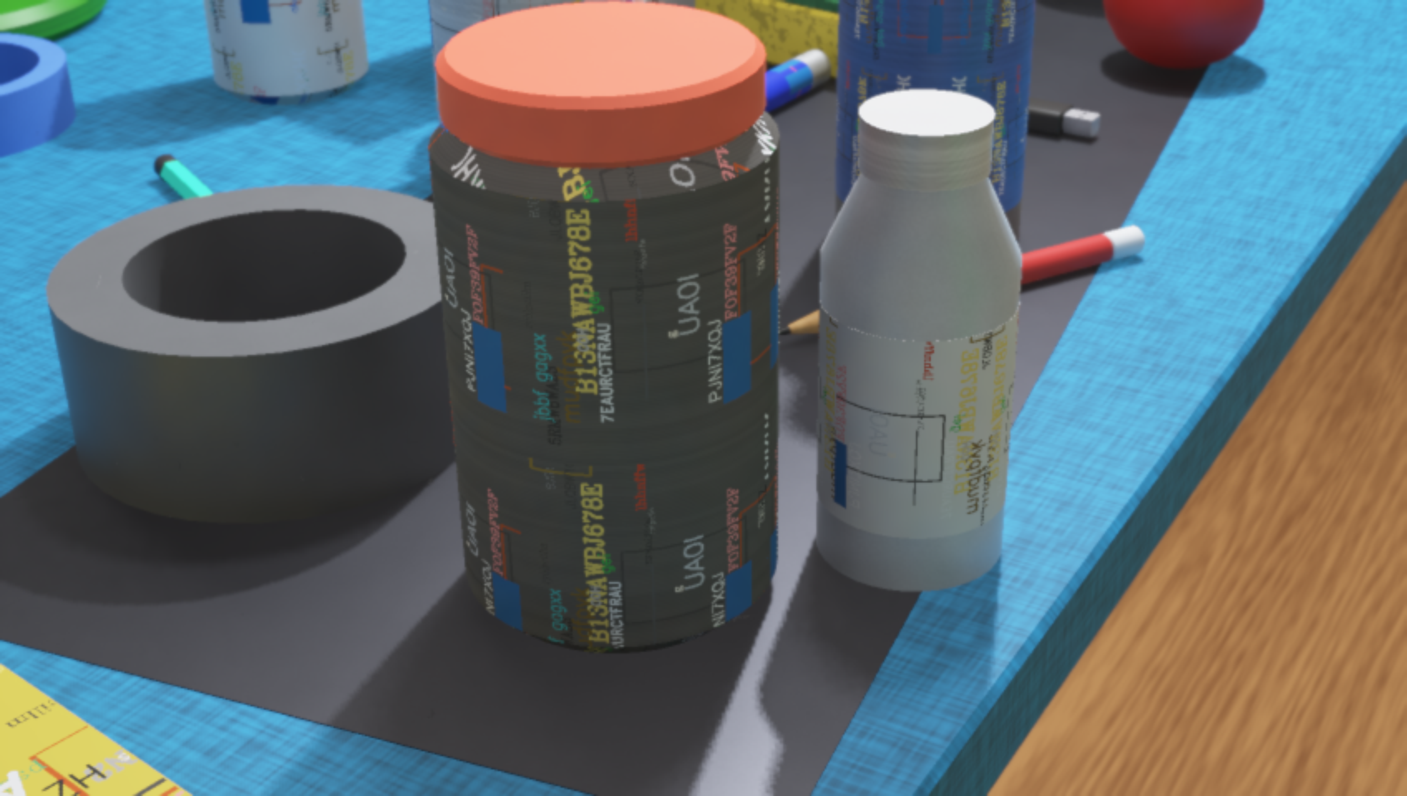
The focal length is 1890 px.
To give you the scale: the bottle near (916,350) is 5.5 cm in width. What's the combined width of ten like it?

55 cm

